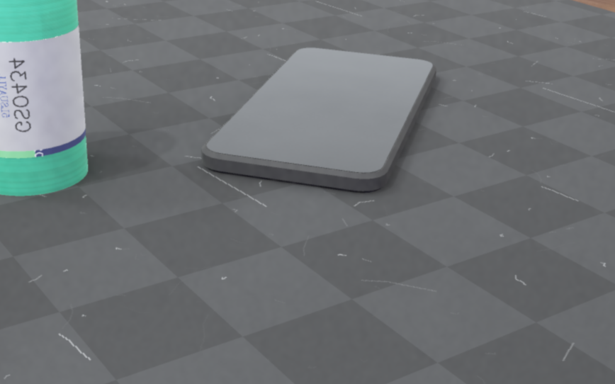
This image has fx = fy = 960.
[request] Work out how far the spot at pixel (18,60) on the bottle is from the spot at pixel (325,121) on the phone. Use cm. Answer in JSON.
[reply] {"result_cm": 13.3}
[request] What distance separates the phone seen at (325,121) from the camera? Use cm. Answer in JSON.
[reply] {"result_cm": 40.9}
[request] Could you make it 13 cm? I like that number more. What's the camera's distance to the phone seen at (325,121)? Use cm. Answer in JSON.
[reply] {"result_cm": 40.9}
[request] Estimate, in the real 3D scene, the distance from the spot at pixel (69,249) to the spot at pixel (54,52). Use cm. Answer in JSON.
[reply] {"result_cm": 7.1}
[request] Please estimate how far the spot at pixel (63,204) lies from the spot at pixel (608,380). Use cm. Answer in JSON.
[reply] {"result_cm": 19.5}
